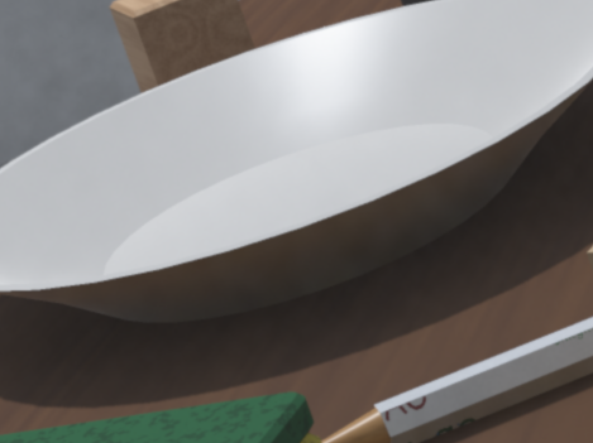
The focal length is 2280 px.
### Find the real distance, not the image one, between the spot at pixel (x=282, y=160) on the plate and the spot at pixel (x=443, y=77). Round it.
4 cm.

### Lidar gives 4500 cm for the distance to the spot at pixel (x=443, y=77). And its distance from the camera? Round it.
It looks closer to 55 cm, so I'd double-check that 4500 cm.

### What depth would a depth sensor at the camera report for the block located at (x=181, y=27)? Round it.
66 cm.

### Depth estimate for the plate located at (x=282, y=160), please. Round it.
55 cm.

